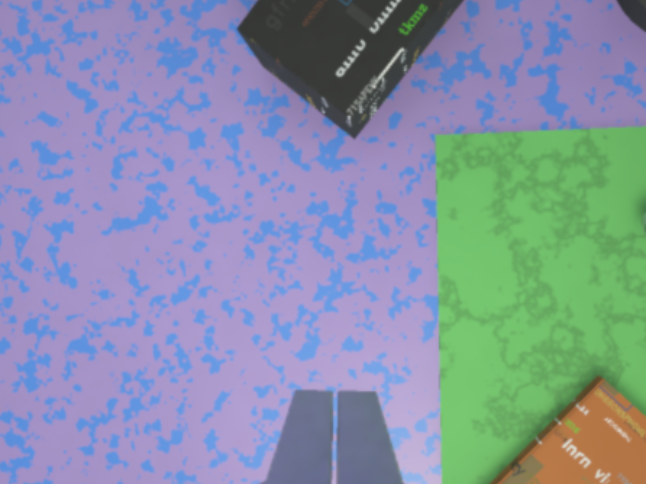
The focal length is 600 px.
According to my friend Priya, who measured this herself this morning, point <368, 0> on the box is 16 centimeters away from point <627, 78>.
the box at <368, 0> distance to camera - 27.5 centimeters
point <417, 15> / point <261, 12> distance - 7.1 centimeters
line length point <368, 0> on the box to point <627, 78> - 16 centimeters
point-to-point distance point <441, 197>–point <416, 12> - 10.8 centimeters
